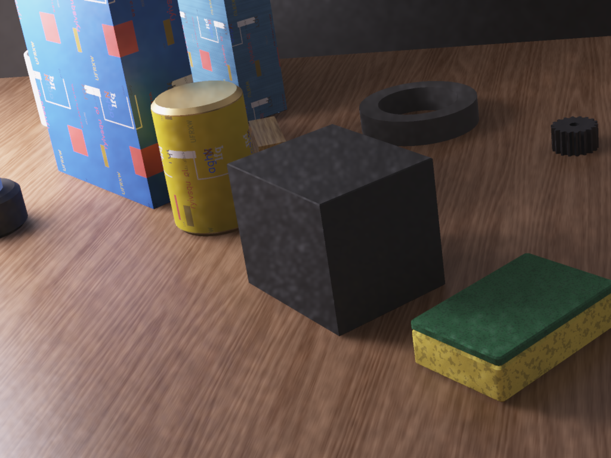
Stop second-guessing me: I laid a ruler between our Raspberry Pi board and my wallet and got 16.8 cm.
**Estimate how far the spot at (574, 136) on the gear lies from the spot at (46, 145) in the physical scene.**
Around 55 cm

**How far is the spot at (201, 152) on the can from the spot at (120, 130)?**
Around 12.4 cm

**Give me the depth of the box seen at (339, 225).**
Around 69.5 cm

